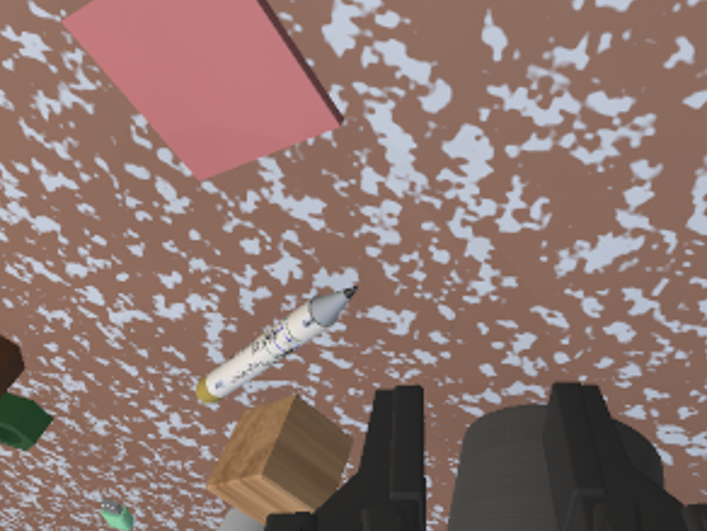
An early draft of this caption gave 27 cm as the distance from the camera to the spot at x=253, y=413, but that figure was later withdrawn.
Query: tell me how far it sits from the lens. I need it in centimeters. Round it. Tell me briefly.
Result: About 32 cm from the camera.
